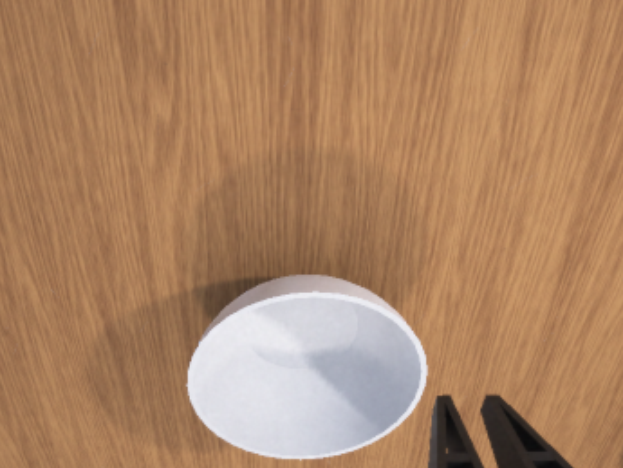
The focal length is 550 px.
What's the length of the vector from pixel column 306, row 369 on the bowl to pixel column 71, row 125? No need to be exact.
19 cm
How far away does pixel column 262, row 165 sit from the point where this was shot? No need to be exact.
27 cm
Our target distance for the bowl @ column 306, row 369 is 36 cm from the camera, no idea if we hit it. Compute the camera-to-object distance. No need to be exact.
34 cm
